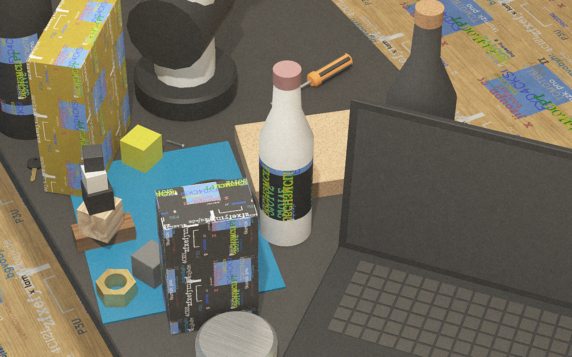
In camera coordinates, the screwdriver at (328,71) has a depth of 1.82 m.
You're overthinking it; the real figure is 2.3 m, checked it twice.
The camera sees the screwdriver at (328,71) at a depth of 2.3 m.
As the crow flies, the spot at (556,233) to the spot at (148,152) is 0.64 m.
